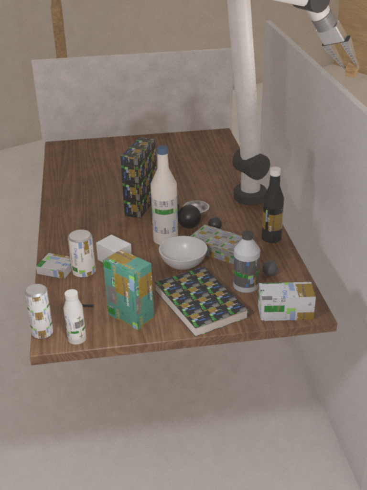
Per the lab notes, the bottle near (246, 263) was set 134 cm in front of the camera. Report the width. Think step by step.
Depth ~ 134.0 cm (as stated)
Edges: (233, 260), (259, 261)
Span in the image = sqrt((259 - 233)**2 + (261 - 260)**2) = 26 px
Focal length ~ 670 px
True span = depth * span in the image / focal length = 134.0 * 26 / 670 = 5.2 cm
